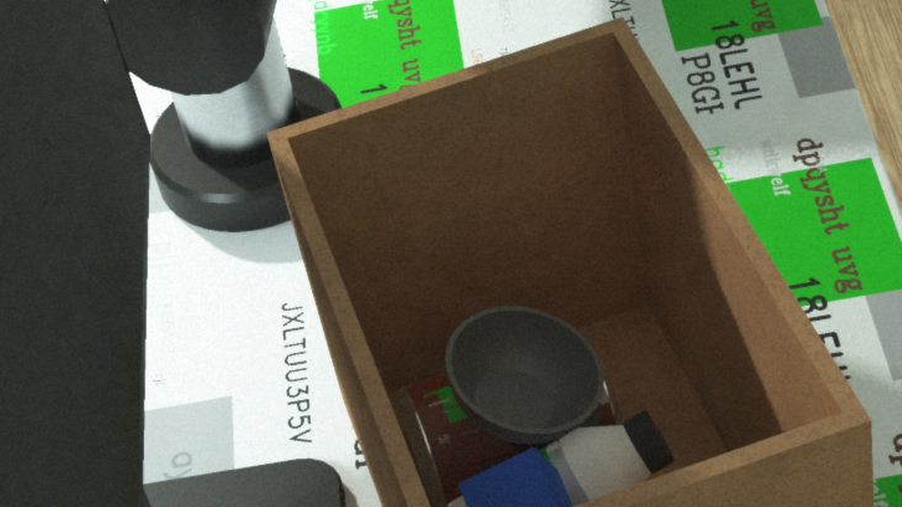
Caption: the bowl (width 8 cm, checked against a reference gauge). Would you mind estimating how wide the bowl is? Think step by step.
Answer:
Real size ≈ 8.0 cm, as given
So the width is 8.0 cm.
